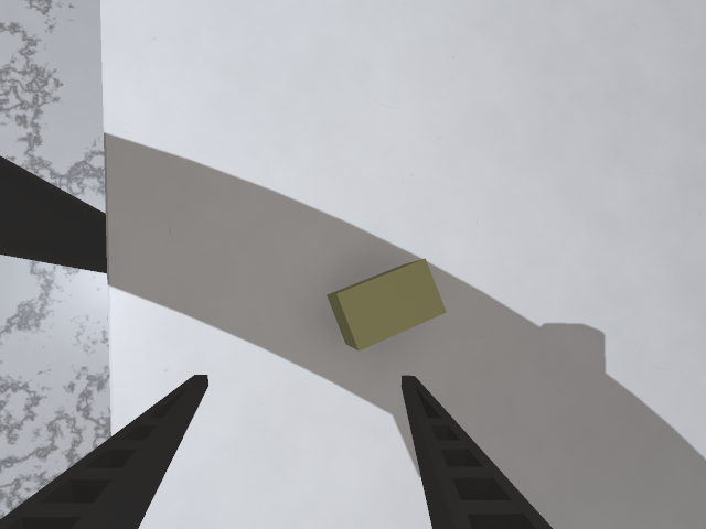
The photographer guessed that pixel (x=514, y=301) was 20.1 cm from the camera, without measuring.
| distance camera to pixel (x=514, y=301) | 29.4 cm |
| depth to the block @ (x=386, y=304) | 23.2 cm |
